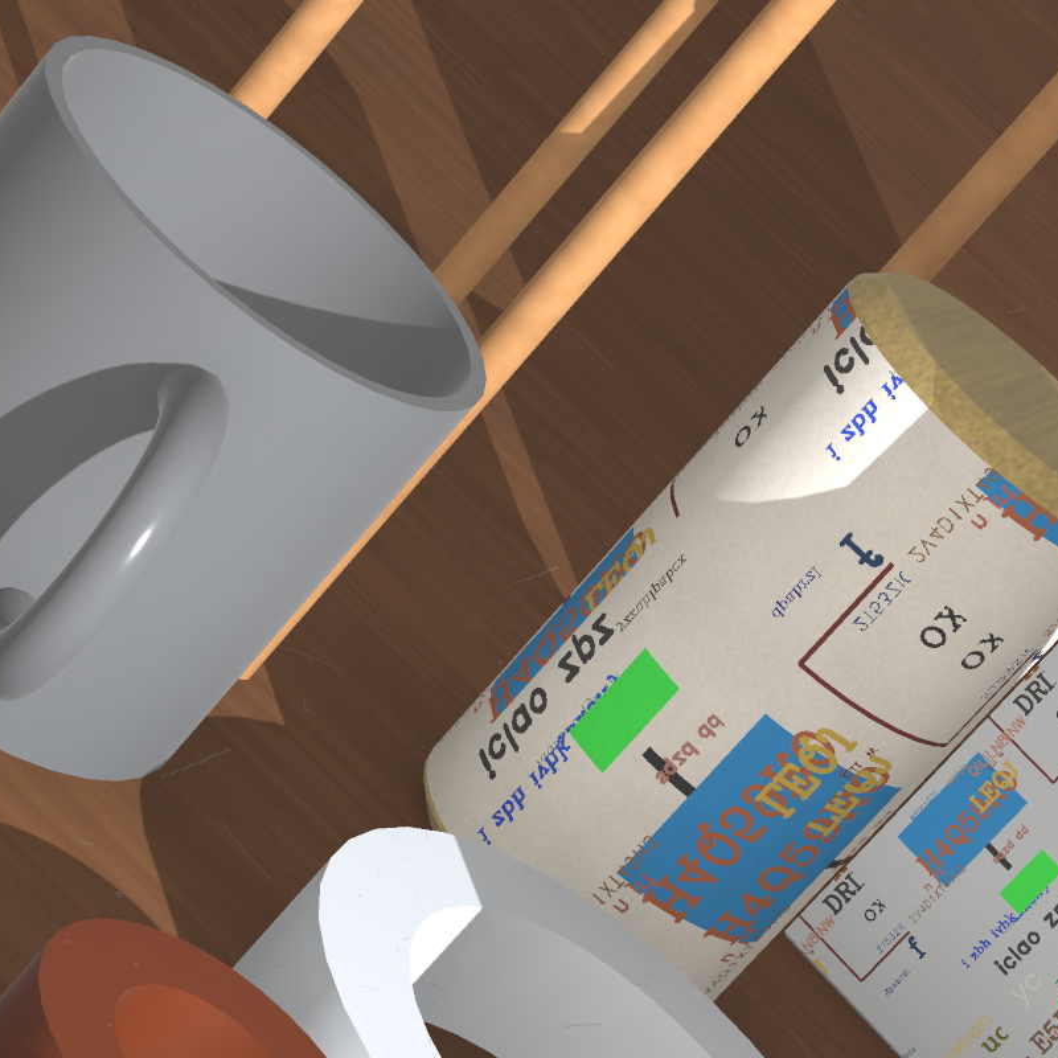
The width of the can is 65 mm.
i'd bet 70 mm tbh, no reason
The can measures 65 mm across.
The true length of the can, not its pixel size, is 120 mm.
